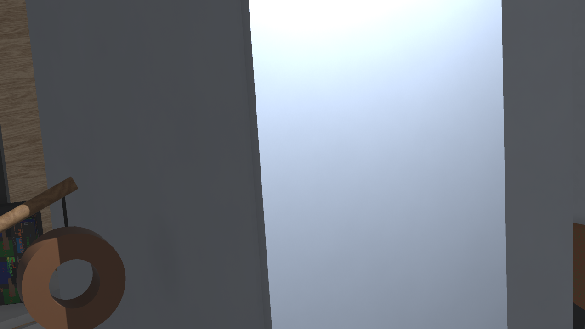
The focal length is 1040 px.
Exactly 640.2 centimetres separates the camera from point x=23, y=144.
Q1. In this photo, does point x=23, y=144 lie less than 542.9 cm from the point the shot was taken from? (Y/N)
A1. N

